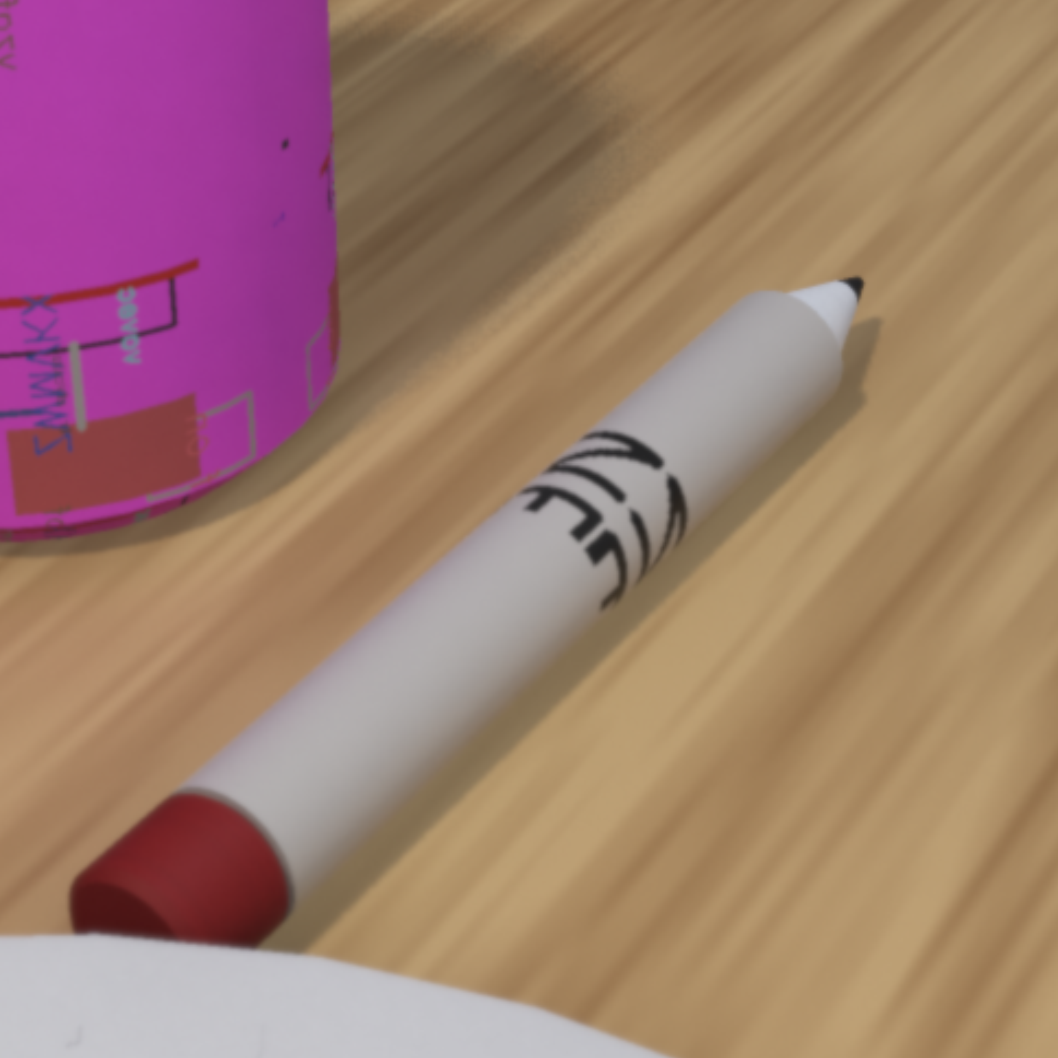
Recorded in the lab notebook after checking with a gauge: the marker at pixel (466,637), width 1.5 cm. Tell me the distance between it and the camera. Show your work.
Actual size = 1.5 cm (given)
Endpoints: (434, 567), (533, 681)
Apparent size = sqrt((533 - 434)^2 + (681 - 567)^2) = 151 px
Focal length ≈ 2950 px
Distance from the camera = focal length * actual size / apparent size = 2950 * 1.5 / 151 = 29.3 cm
